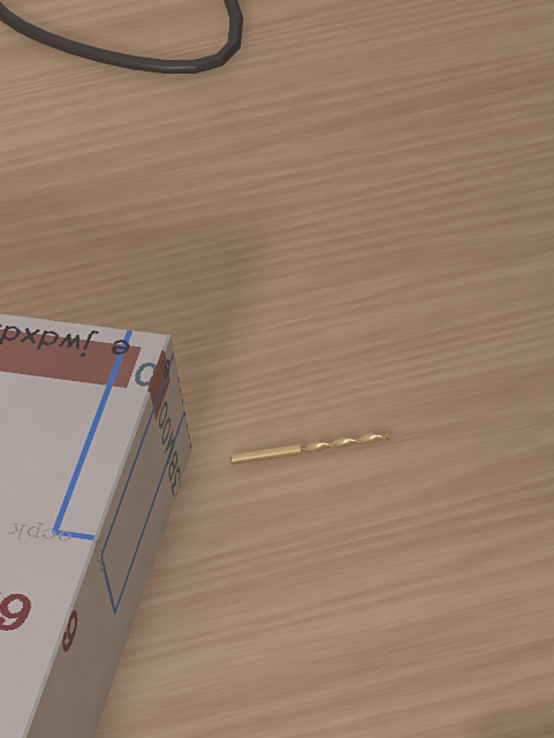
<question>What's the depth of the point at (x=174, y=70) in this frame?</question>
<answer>It's roughly 87 cm from the lens.</answer>
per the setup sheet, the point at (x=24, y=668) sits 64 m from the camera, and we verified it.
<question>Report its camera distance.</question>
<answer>I think there's been a mix-up: it looks like 64 cm, not 64 m.</answer>
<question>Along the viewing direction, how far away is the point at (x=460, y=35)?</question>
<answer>Looks like 87 cm.</answer>
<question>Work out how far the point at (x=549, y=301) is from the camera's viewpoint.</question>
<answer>The point at (x=549, y=301) sits about 78 cm away.</answer>
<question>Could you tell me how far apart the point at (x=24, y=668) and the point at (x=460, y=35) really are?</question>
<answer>My estimate is 33 cm.</answer>
